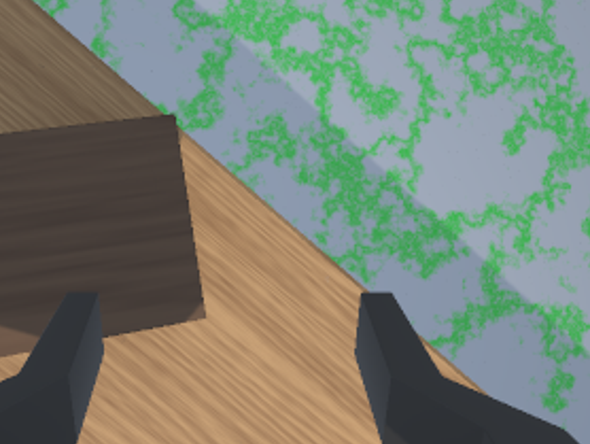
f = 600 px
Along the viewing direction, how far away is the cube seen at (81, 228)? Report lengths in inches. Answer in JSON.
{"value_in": 5.6}
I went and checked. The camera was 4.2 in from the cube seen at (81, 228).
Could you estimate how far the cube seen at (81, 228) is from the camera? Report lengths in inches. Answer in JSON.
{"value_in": 4.2}
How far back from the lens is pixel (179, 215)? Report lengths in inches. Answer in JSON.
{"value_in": 4.4}
